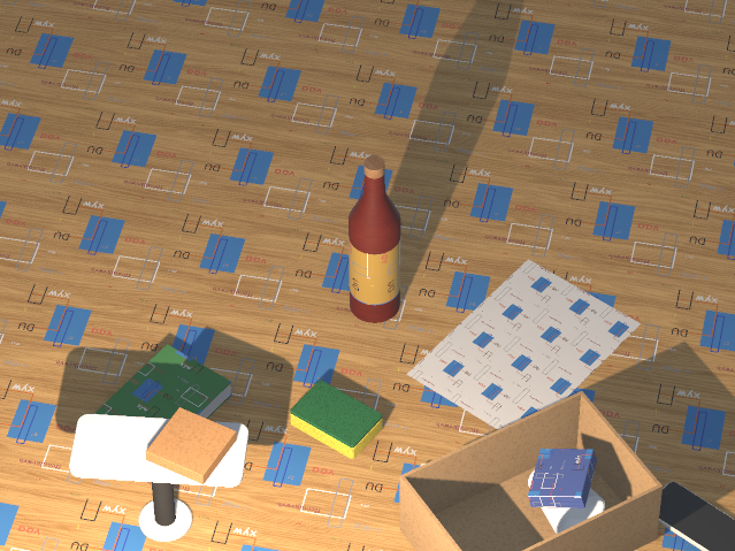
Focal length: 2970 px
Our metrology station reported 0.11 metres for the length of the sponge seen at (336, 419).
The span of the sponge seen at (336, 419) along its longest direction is 0.11 metres.
